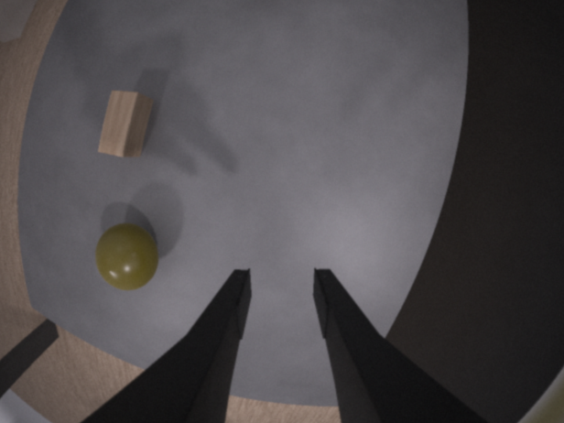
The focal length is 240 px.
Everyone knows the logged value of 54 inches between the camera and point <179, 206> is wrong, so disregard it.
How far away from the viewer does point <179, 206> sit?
9.4 inches
